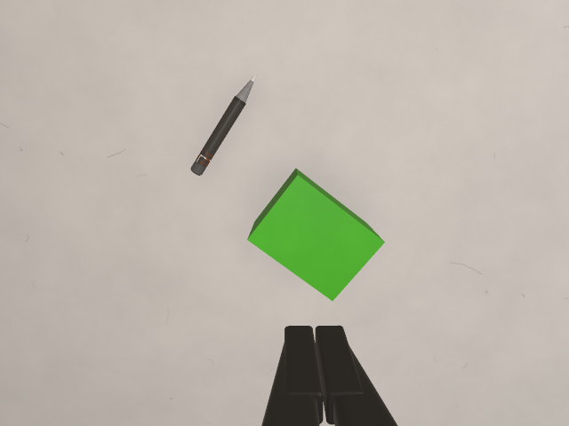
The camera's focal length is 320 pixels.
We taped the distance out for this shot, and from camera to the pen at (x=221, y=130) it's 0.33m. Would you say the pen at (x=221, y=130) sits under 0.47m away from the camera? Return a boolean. true
